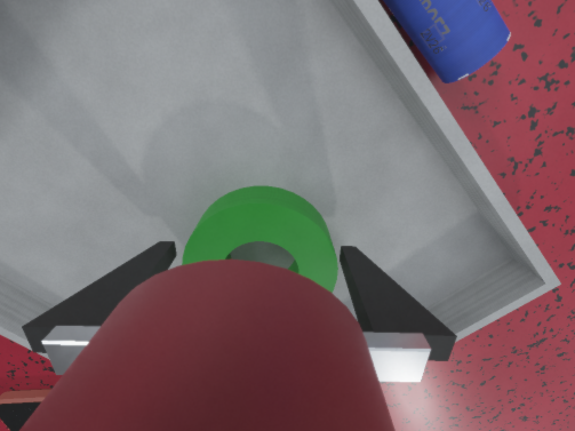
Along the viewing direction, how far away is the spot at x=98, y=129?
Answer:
0.11 metres
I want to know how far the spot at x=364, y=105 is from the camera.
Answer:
0.108 metres
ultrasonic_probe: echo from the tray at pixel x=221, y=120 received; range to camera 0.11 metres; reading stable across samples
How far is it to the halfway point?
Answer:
0.055 metres
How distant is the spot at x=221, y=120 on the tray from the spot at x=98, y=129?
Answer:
0.048 metres
